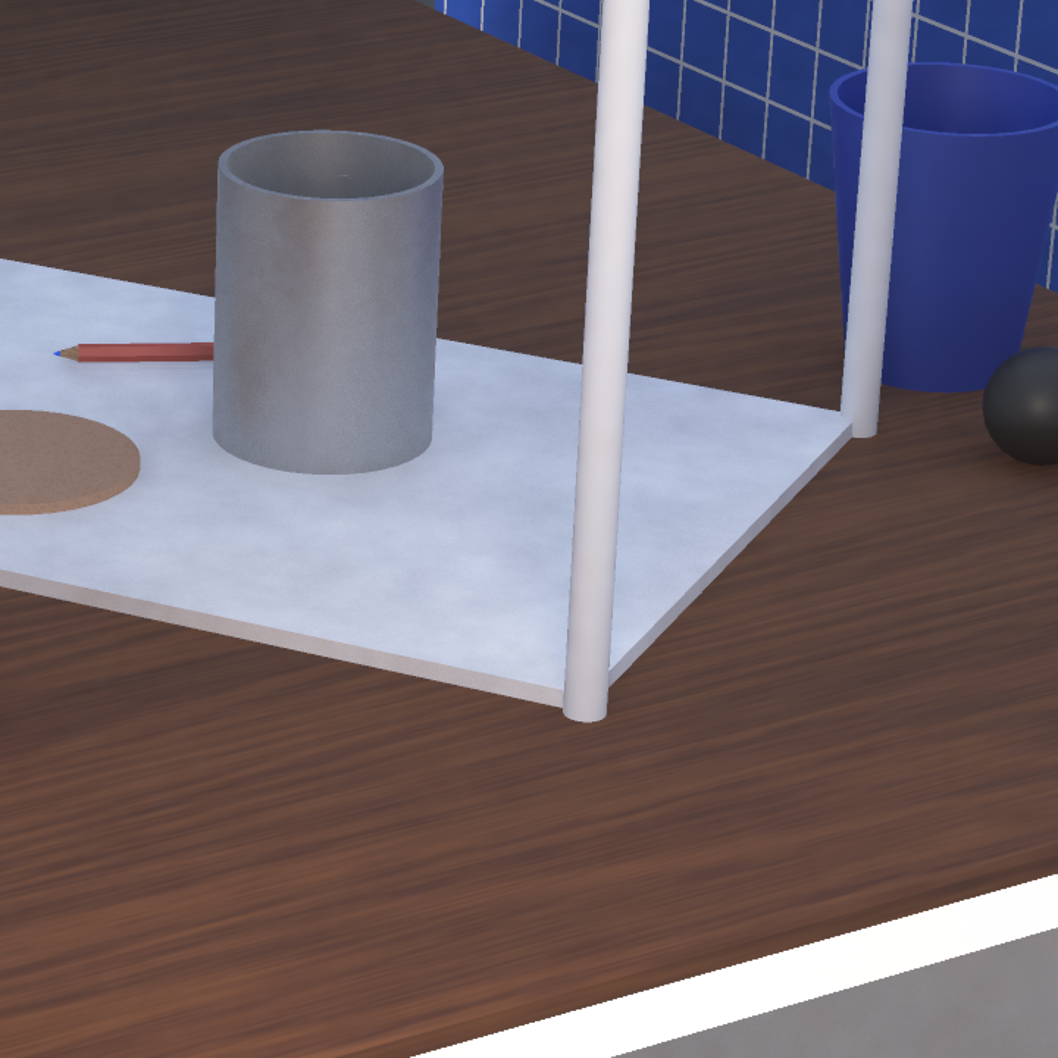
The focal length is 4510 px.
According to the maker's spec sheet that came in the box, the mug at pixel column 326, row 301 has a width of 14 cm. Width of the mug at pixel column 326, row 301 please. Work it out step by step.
Real size ~ 14.0 cm (as stated)
So the width is 14.0 cm.
